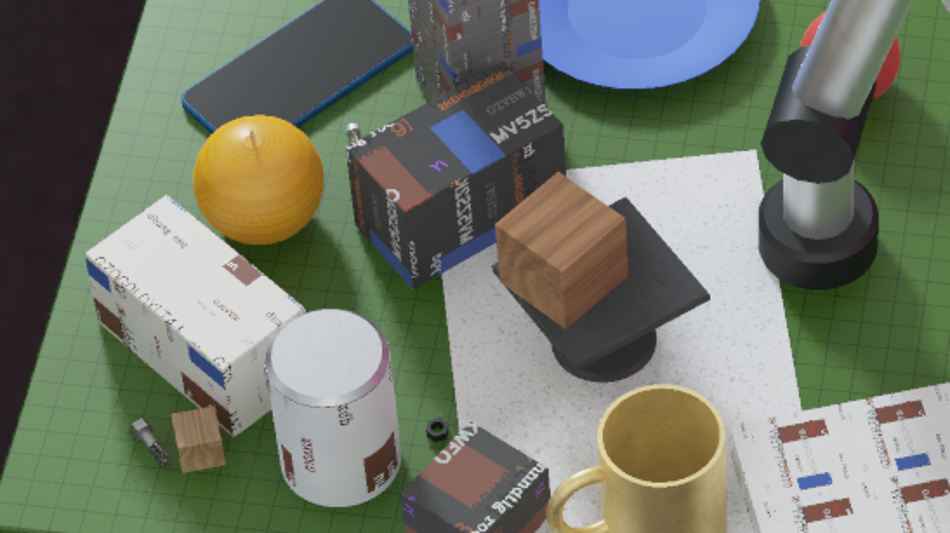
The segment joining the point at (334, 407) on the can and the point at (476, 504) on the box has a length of 0.1 m.
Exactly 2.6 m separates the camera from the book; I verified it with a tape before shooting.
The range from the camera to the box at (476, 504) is 2.6 m.
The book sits 2.6 m from the camera.
